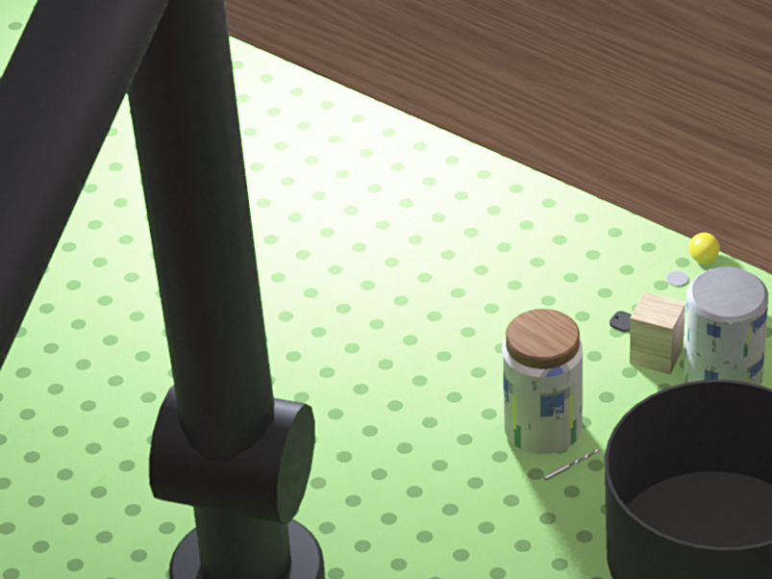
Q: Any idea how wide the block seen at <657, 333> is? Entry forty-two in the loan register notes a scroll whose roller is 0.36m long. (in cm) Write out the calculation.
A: Depth ≈ 266.7 cm
Edge pixels: (629, 326), (683, 339)
Apparent size = √((683 - 629)² + (339 - 326)²) = 56 px
Focal length ≈ 2890 px
Actual size = depth × apparent size / focal length = 266.7 × 56 / 2890 = 5.2 cm
